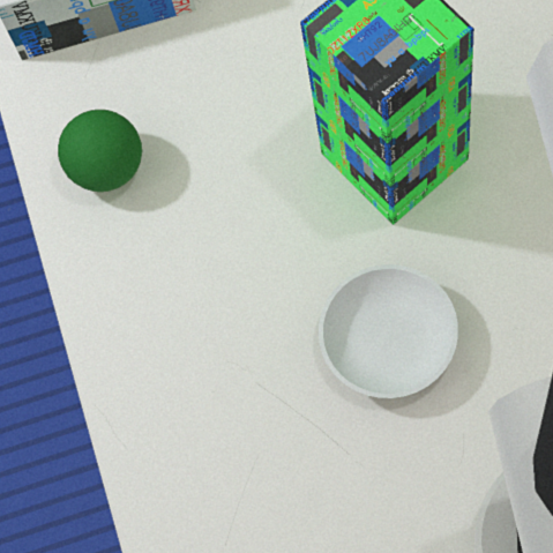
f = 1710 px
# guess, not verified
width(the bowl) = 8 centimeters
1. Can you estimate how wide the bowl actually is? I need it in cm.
9
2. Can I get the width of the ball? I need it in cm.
5
